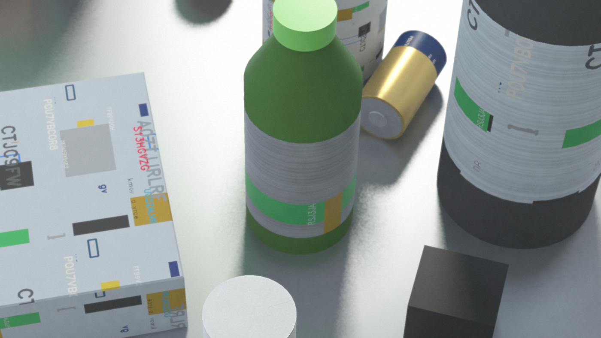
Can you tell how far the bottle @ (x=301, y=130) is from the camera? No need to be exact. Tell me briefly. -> Around 66 cm.
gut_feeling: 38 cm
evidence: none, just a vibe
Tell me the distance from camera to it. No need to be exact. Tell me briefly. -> About 66 cm.
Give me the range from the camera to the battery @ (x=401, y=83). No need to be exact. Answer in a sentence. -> The depth is 77 cm.
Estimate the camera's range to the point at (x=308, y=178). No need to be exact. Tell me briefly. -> Around 69 cm.
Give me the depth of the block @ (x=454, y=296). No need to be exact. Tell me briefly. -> About 67 cm.
